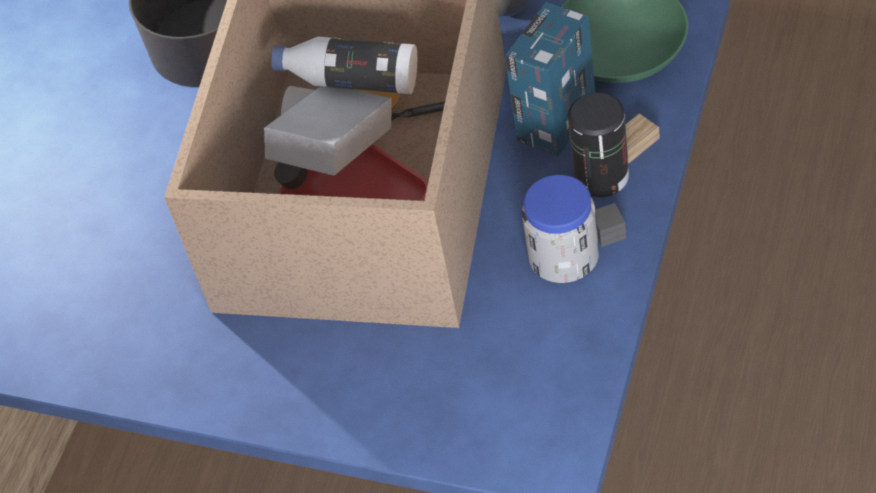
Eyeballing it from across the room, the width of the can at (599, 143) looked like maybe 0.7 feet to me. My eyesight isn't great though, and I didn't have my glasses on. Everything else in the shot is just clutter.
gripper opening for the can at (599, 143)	0.2 feet.
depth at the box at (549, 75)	6.6 feet.
